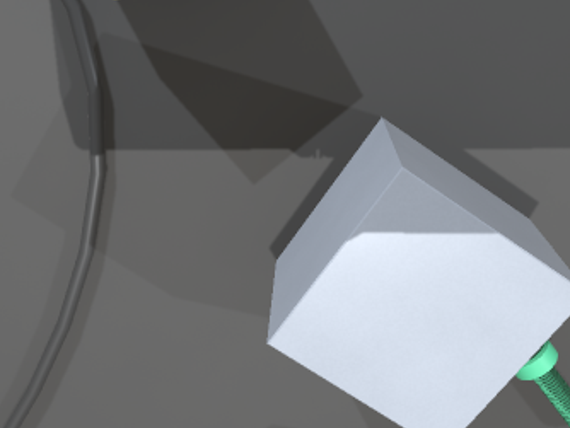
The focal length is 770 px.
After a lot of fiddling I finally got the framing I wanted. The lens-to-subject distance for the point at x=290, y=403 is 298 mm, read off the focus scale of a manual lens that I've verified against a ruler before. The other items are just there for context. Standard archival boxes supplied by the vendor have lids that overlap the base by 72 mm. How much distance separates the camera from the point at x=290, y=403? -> 298 mm.
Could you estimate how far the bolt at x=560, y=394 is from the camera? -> 279 mm.
